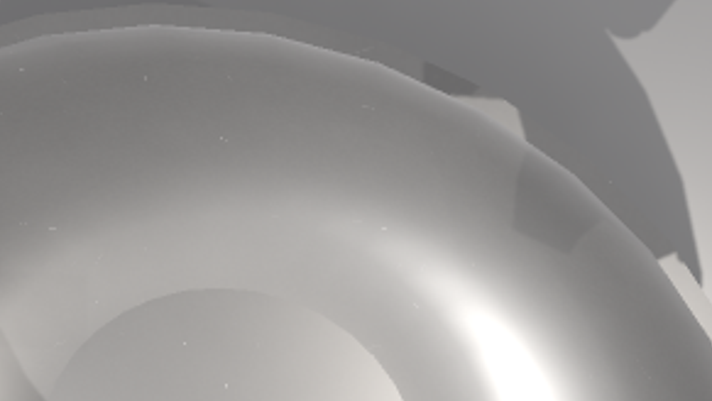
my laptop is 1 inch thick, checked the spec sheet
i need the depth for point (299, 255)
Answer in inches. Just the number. 9
